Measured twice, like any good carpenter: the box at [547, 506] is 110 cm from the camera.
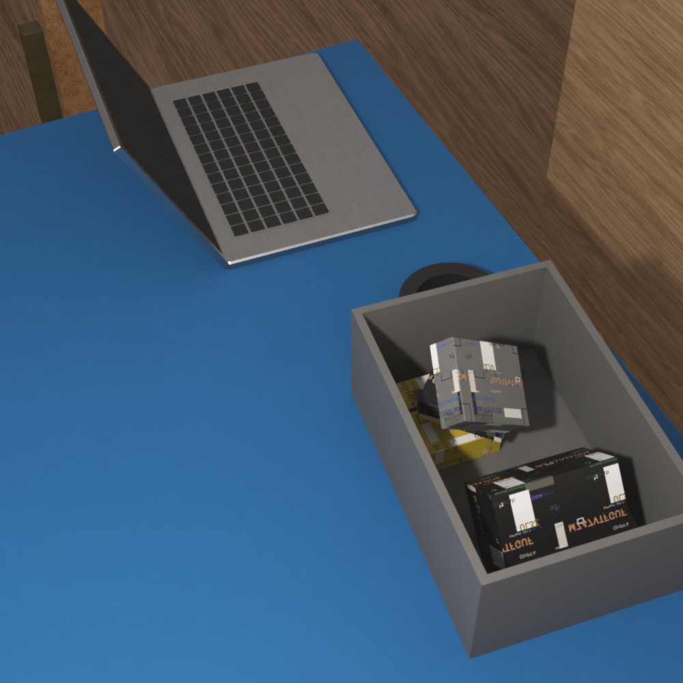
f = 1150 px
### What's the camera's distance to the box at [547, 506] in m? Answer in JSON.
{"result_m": 1.1}

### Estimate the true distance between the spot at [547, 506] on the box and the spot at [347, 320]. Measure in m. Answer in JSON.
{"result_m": 0.393}

